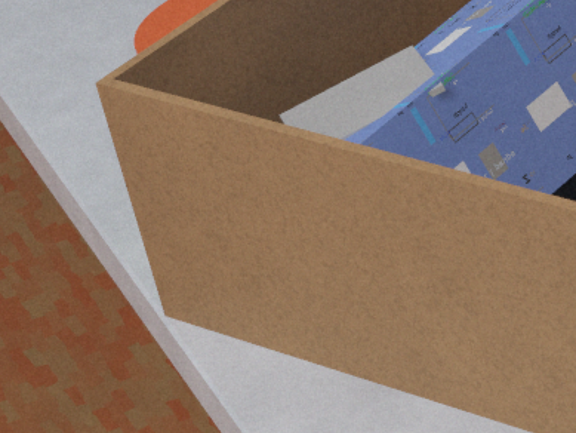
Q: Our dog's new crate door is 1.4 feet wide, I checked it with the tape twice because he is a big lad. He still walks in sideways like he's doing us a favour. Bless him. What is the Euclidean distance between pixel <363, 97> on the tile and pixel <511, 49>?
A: around 0.2 feet
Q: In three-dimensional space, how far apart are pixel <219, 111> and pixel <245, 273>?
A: around 0.3 feet
